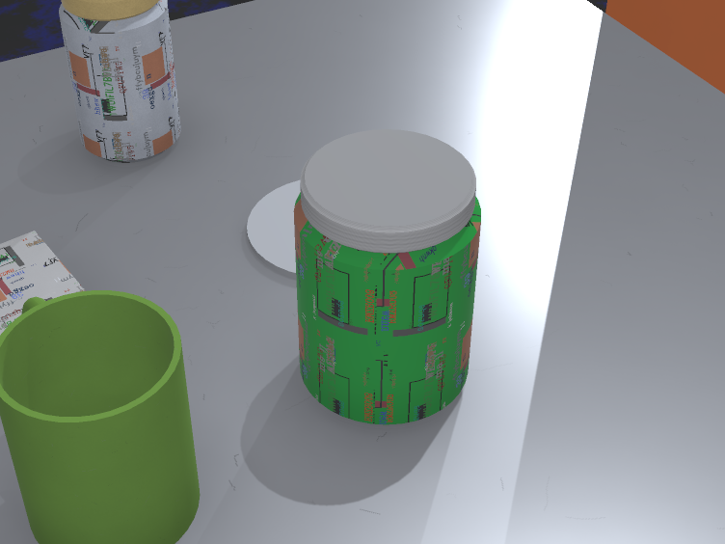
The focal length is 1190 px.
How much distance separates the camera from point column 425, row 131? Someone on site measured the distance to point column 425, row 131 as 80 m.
That 80 m doesn't fit this picture. I'd estimate 79.7 cm.
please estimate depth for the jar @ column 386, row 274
52.4 cm.
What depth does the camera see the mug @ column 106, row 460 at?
48.1 cm.
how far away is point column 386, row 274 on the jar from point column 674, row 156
32.4 cm.
